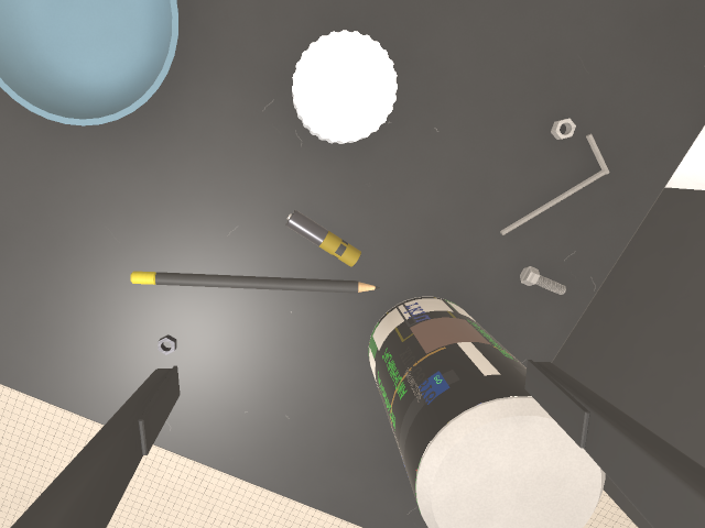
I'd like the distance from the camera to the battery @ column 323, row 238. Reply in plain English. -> The battery @ column 323, row 238 sits about 24.4 cm away.
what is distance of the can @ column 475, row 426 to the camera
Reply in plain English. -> It's roughly 15.2 cm from the lens.
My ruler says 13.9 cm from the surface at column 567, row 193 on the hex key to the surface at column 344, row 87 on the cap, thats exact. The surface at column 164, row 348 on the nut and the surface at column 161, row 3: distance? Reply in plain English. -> I get 18.4 cm.
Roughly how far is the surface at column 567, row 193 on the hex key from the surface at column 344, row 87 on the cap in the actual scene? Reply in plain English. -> According to the information above, 13.9 cm.
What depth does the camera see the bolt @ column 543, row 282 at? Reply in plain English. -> It's 26.9 cm away.
